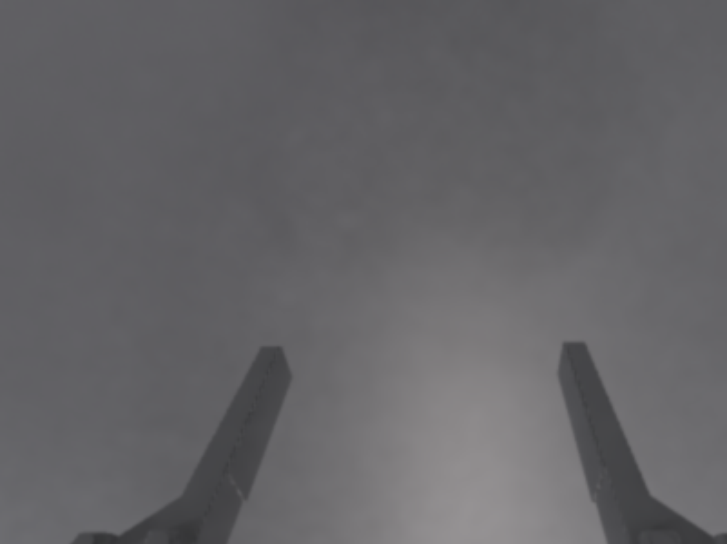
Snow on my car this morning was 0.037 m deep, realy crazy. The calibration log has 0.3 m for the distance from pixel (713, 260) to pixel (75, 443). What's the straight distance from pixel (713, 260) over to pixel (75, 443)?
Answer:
0.3 m
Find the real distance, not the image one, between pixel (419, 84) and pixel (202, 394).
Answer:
about 0.166 m
